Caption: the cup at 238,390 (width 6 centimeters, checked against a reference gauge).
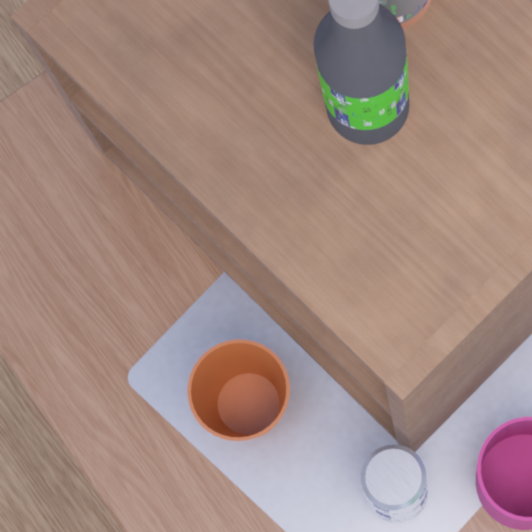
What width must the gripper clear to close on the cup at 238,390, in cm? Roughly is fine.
You said it's 6 centimeters.

